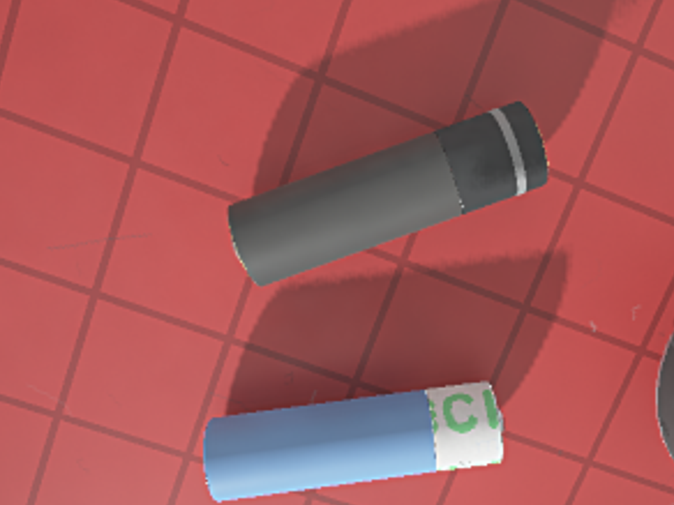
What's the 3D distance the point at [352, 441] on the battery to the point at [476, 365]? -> Close to 28mm.
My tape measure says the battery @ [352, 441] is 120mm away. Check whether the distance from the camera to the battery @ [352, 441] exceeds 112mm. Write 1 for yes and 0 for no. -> 1
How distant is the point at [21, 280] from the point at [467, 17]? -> Straight line: 96mm.
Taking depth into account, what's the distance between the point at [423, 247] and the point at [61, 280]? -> I get 69mm.
